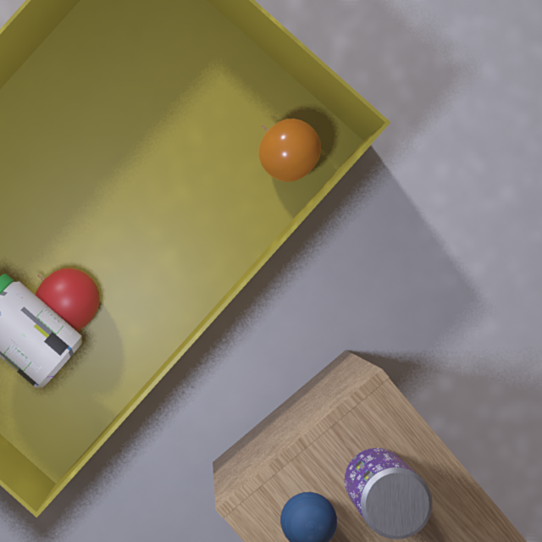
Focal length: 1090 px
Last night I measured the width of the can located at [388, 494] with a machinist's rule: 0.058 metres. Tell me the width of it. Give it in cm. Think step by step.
Physical span = 5.8 cm (your figure)
Answer: 5.8 cm
